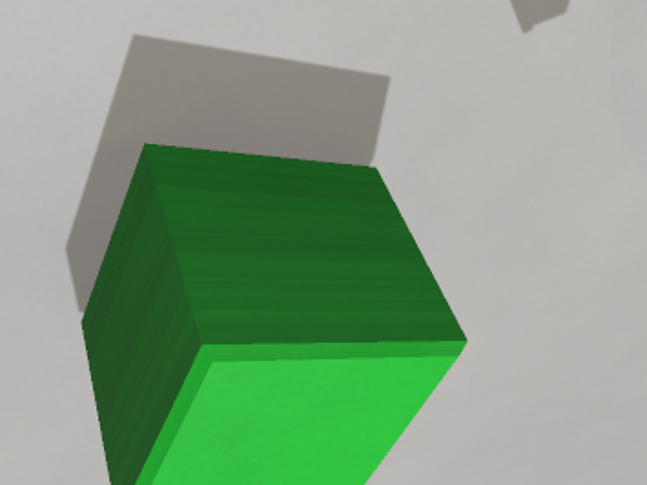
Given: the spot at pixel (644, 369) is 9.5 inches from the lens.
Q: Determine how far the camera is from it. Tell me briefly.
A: Along the camera's viewing axis, the spot at pixel (644, 369) is 9.5 inches out.
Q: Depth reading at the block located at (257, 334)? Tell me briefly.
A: The camera sees the block located at (257, 334) at a depth of 4.4 inches.
